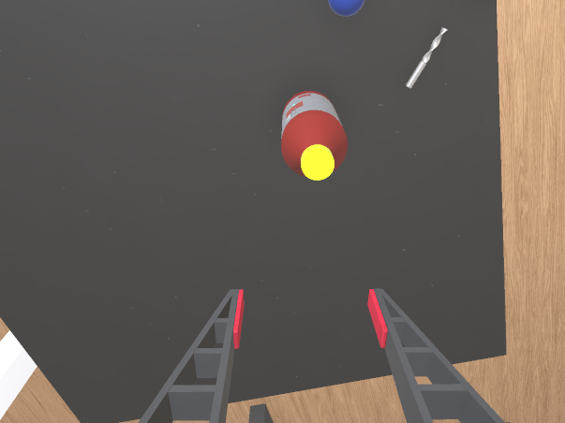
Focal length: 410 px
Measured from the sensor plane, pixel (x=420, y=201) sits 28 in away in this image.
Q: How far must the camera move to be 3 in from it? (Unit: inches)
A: 25 in
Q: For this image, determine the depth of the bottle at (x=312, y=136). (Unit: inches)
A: 18.8 in
